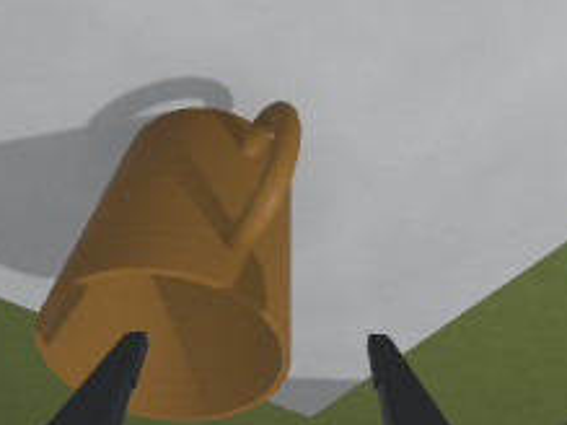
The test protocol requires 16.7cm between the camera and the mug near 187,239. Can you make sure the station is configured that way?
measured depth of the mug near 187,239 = 15.1cm
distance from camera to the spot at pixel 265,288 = 15.6cm
